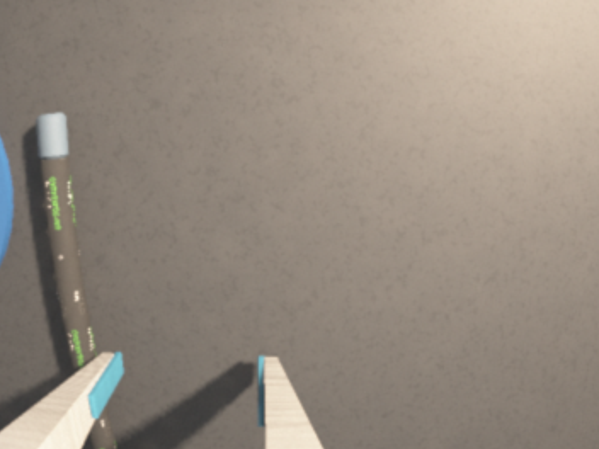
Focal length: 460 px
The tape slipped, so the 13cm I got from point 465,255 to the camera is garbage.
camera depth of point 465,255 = 15cm
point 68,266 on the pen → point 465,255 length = 13cm
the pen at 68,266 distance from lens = 13cm
